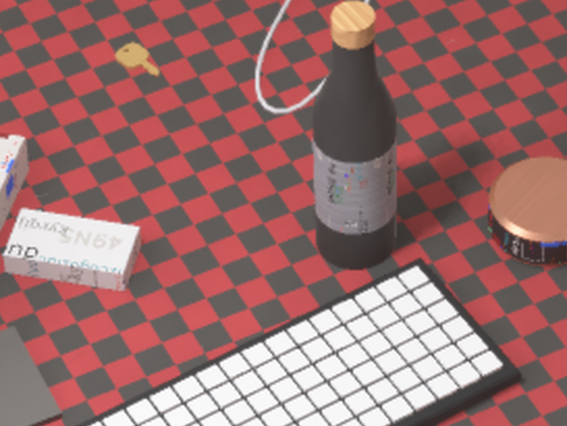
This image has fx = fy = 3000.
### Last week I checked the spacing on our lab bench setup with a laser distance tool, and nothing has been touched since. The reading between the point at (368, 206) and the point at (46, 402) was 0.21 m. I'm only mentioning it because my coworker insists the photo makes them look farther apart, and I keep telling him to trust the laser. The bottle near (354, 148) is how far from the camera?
It's 1.65 m away.

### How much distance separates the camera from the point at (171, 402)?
Depth: 1.64 m.

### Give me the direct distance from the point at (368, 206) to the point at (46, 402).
Straight line: 0.21 m.

